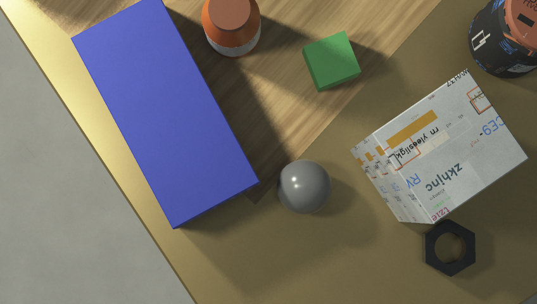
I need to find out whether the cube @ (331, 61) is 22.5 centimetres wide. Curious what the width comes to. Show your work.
Depth ≈ 88.3 cm
Edge pixels: (309, 70), (353, 52)
Size in pixels = √((353 - 309)² + (70 - 52)²) = 48 px
Focal length ≈ 1160 px
Physical size = depth × size in pixels / focal length = 88.3 × 48 / 1160 = 3.7 cm
